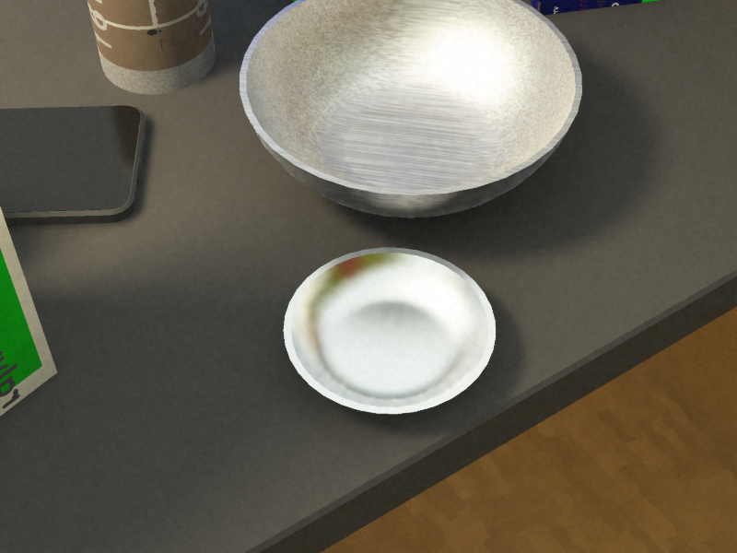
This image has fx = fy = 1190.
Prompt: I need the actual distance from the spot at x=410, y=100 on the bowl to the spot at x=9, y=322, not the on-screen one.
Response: 0.234 m

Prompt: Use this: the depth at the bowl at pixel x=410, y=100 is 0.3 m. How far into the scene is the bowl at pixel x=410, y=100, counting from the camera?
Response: 0.3 m

